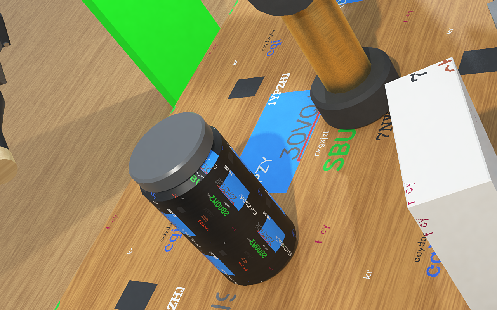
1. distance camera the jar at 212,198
49.3 cm
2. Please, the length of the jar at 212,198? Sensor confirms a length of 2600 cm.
It looks closer to 15.6 cm, so I'd double-check that 2600 cm.
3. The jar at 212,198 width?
7.3 cm
